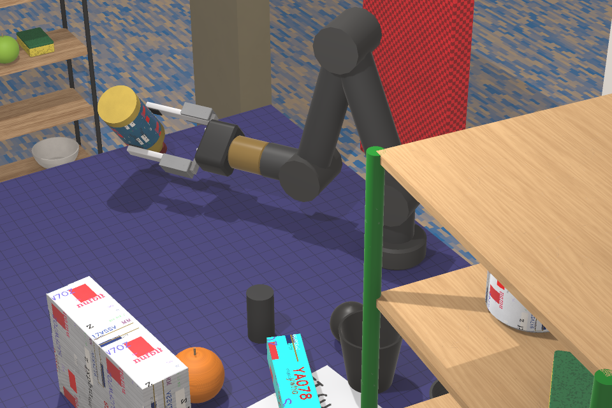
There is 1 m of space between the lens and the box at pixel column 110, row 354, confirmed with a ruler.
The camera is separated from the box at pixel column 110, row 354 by 1 m.
